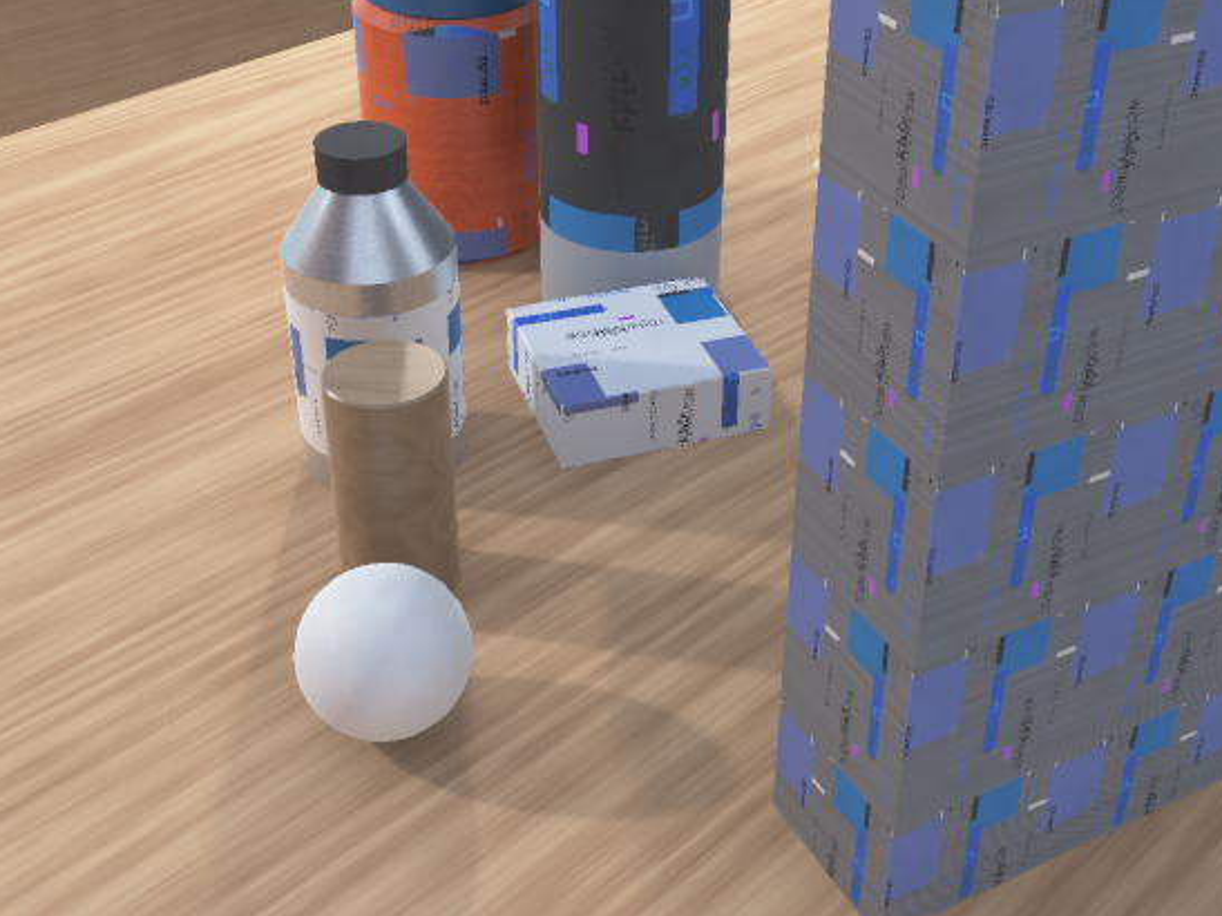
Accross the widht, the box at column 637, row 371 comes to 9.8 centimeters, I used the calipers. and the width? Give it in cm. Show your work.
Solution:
Real size = 9.8 cm (from the question)
Answer: 9.8 cm
